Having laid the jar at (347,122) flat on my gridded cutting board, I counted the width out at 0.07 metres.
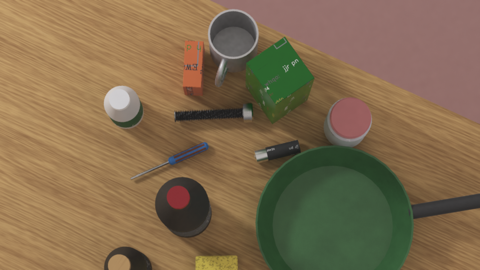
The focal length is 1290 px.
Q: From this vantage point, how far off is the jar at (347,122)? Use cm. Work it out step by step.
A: Real span: about 7.0 cm (as stated)
Edge pixels: (327, 113), (368, 131)
Span in pixels = sqrt((368 - 327)^2 + (131 - 113)^2) = 45 px
Distance = focal length * real span / span in pixels = 1290 * 7.0 / 45 = 200.7 cm
